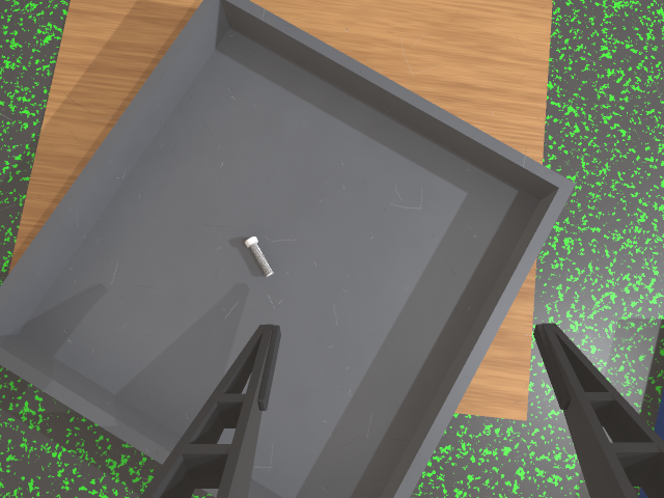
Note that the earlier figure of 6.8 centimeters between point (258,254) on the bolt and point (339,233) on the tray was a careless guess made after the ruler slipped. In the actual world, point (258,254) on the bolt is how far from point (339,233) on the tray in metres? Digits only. 0.052
